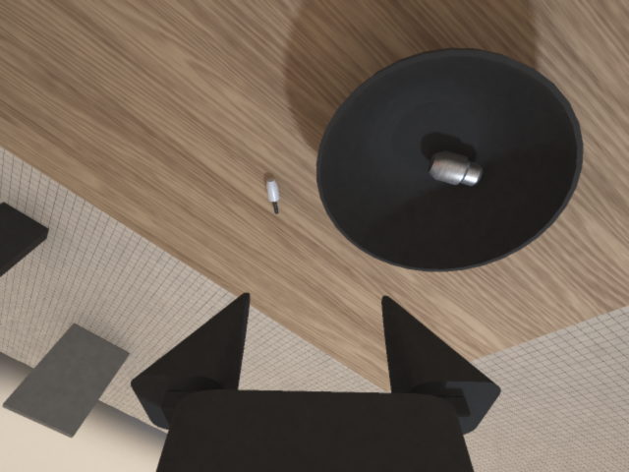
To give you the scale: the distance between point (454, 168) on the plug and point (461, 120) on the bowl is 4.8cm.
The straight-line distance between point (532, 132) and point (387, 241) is 16.9cm.
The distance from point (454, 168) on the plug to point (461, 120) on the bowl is 4.8cm.
